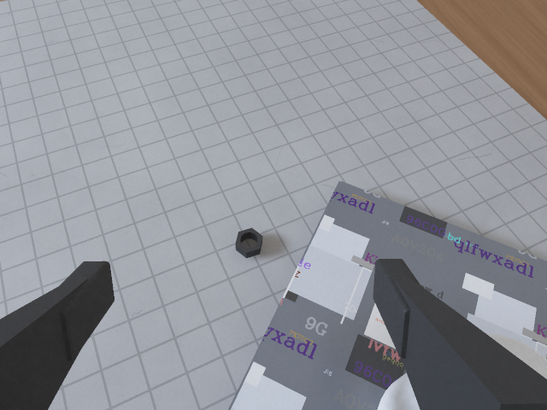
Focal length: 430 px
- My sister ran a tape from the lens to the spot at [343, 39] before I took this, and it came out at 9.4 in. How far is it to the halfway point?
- 4.7 in.
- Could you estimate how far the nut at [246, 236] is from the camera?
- 6.6 in.
